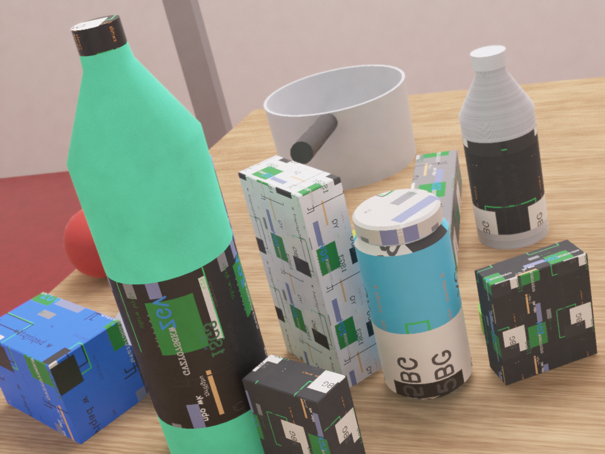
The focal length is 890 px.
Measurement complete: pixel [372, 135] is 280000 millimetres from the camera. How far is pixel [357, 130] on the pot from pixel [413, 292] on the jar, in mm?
420 millimetres

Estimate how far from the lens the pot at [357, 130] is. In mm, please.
992 millimetres

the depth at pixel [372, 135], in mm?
That 280000 millimetres doesn't fit this picture. I'd estimate 1001 millimetres.

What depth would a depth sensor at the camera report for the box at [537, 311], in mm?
621 millimetres

